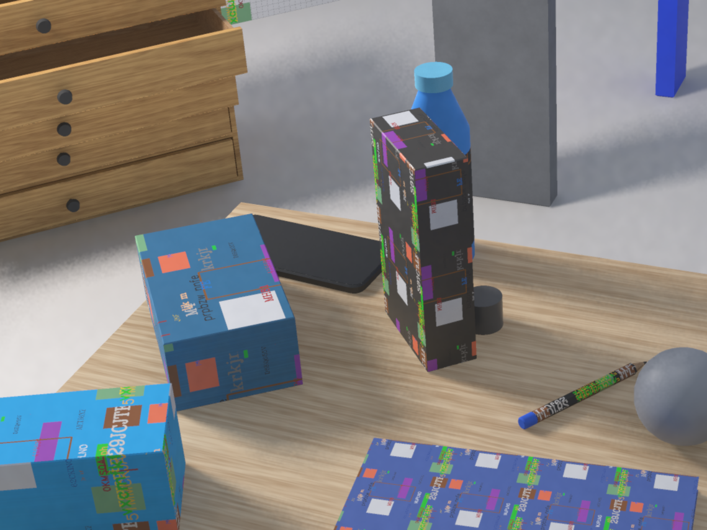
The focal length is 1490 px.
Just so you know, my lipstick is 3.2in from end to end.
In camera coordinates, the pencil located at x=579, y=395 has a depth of 41.9in.
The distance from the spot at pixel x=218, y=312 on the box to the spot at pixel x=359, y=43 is 106.5in.
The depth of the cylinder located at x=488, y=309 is 44.8in.
